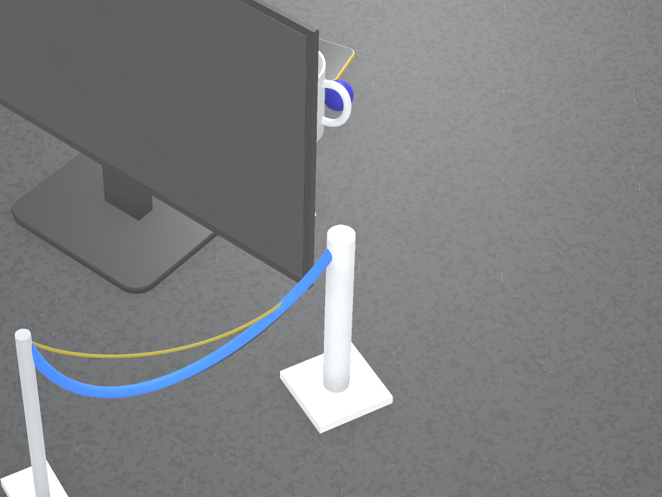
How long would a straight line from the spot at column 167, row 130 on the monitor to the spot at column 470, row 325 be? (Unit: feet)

about 1.4 ft

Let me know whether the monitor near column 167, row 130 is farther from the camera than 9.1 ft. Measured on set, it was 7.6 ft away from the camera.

no

